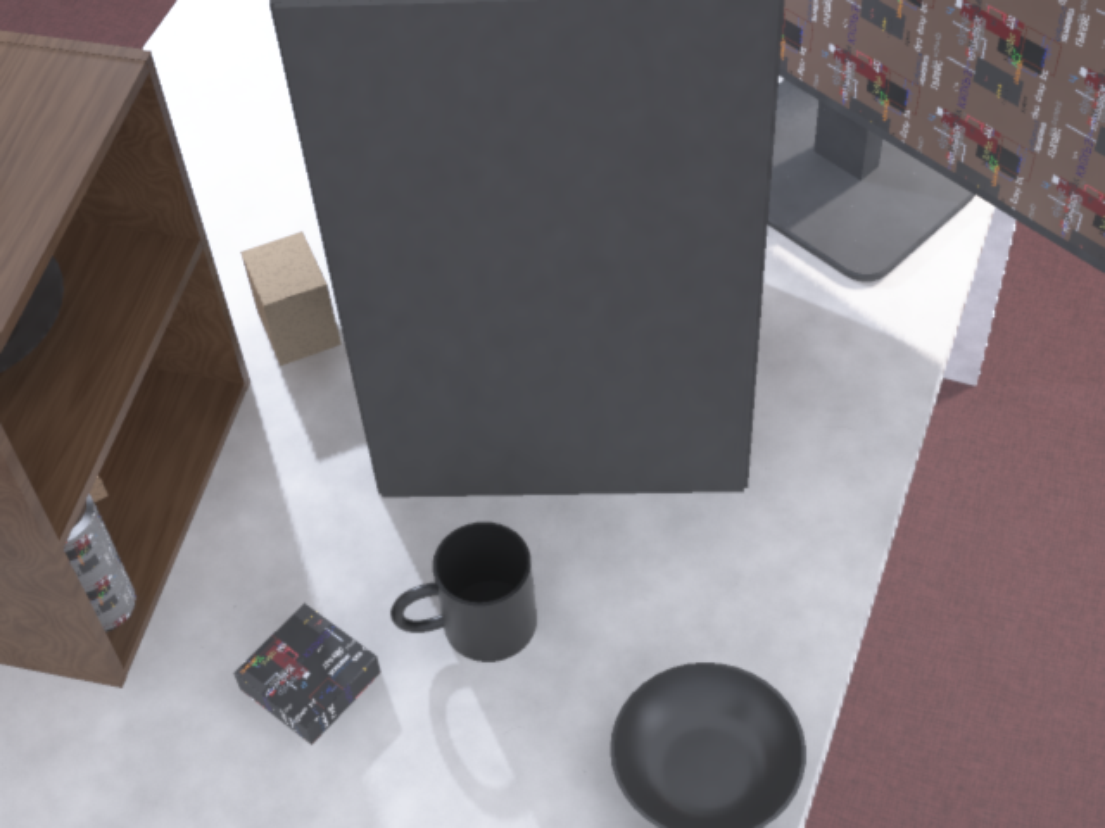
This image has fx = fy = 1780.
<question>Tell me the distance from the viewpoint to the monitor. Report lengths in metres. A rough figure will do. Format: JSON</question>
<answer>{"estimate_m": 1.4}</answer>
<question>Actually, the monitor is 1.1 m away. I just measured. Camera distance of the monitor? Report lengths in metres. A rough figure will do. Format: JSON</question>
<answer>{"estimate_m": 1.1}</answer>
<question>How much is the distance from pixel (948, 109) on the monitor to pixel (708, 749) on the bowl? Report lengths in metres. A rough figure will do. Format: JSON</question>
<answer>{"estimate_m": 0.4}</answer>
